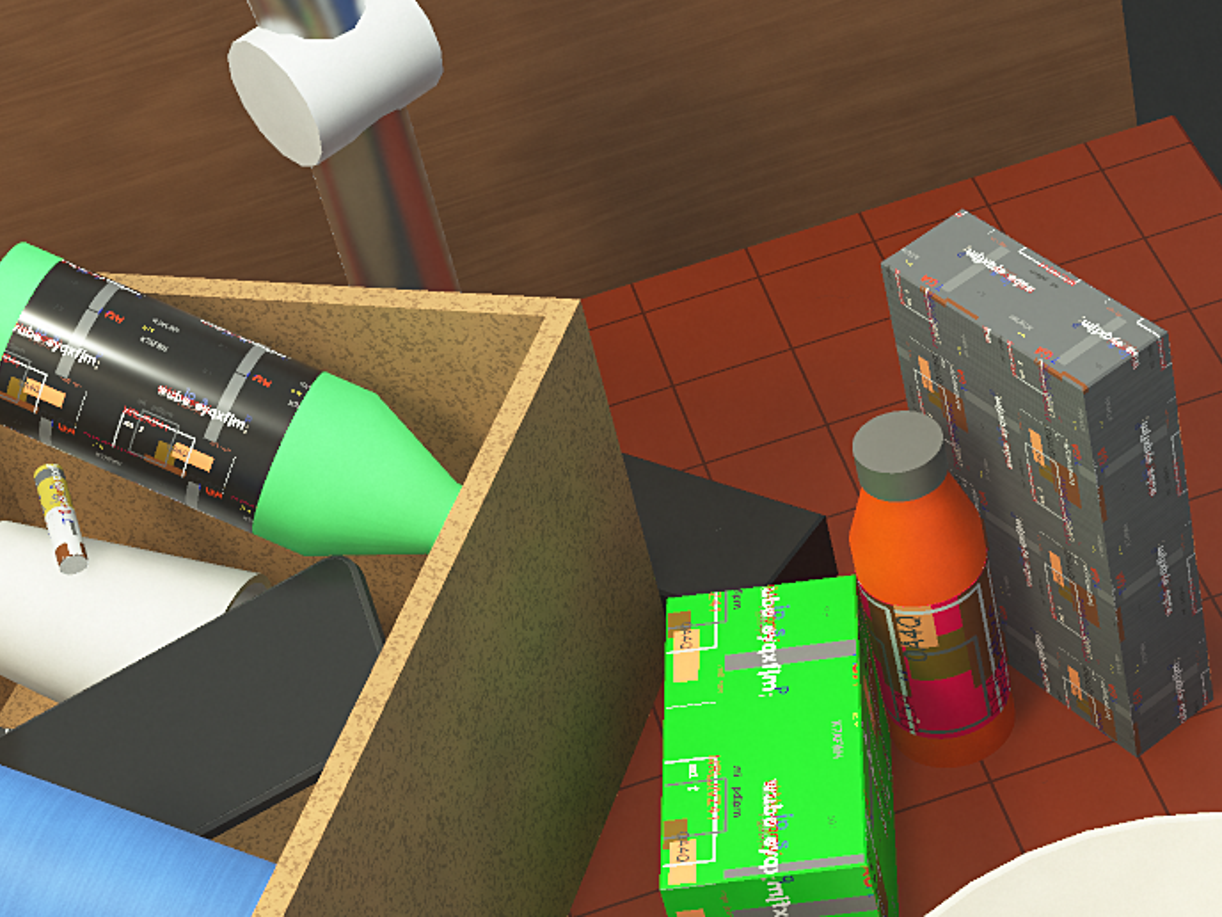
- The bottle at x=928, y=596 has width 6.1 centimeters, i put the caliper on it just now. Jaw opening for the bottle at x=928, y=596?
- 6.1 centimeters
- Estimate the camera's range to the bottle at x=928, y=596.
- 153.1 centimeters
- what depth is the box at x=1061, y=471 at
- 149.5 centimeters
